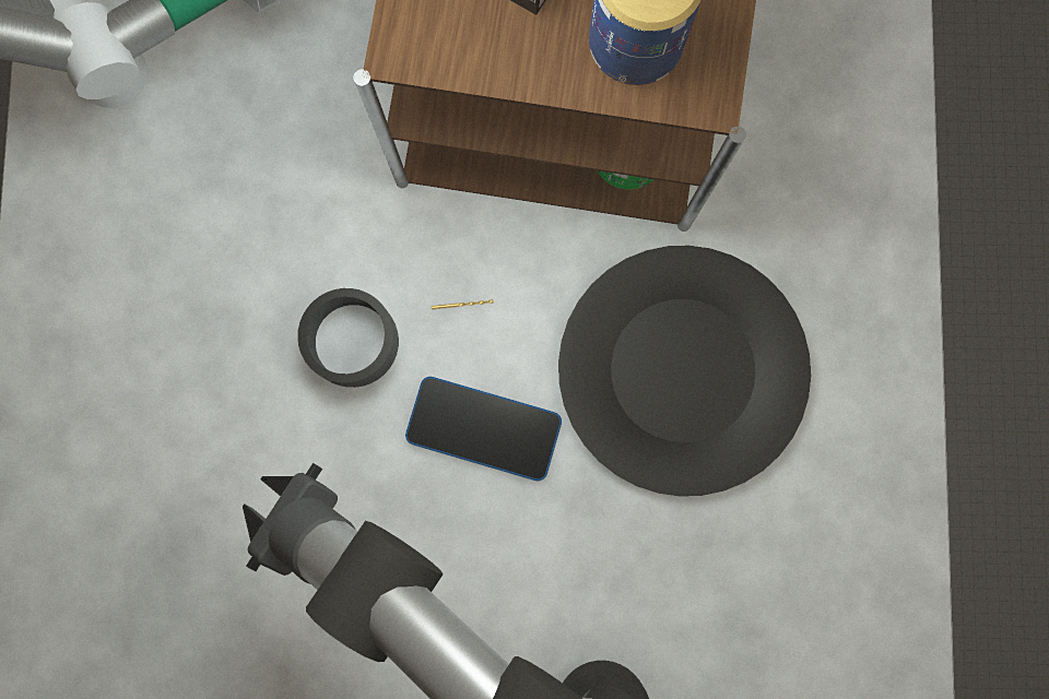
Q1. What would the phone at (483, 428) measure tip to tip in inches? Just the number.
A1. 5.8

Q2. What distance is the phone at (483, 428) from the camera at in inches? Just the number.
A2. 43.7

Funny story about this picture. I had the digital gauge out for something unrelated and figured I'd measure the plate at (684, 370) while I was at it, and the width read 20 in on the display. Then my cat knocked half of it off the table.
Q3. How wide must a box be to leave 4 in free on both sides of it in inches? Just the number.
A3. 28

